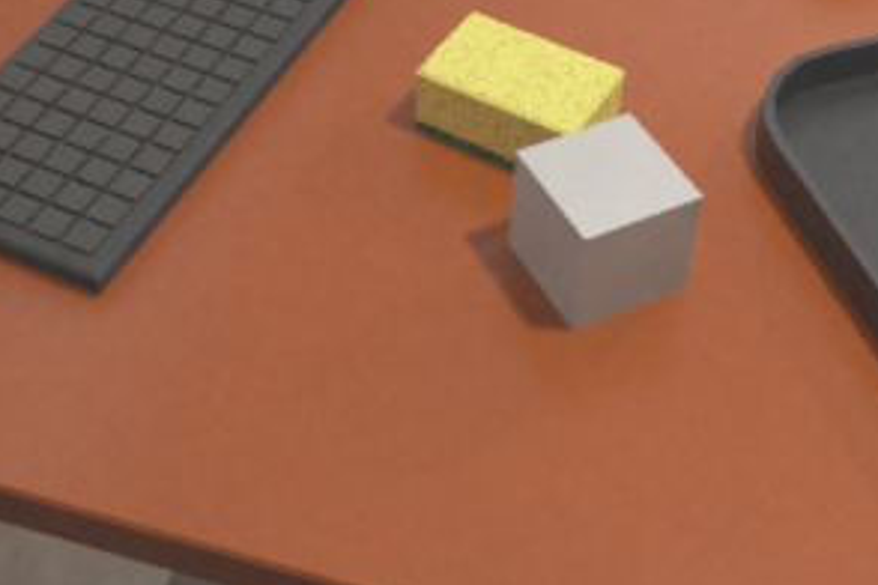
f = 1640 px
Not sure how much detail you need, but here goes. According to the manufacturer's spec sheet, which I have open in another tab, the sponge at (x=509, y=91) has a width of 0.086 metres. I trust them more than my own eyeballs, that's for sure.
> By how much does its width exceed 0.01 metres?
It works out to 0.076 metres.
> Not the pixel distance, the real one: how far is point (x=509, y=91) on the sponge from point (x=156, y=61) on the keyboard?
0.184 metres
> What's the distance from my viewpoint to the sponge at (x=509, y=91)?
0.79 metres from the camera.
